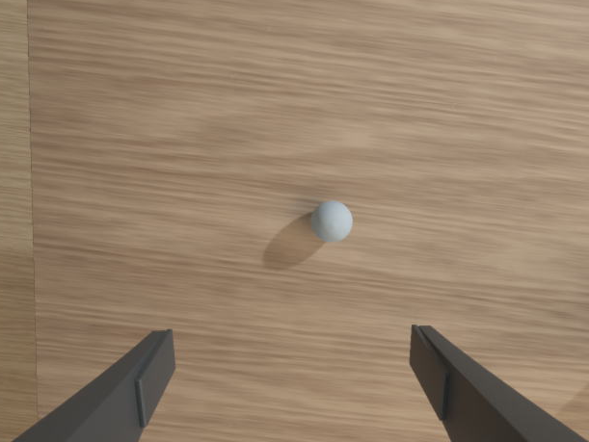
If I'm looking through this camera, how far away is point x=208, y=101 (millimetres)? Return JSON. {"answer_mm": 343}
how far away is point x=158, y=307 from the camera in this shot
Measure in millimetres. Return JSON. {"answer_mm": 387}
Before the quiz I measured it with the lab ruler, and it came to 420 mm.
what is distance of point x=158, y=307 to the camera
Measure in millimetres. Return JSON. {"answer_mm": 420}
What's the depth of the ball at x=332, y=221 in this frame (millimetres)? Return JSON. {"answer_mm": 354}
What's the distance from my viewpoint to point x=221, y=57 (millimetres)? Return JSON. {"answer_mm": 364}
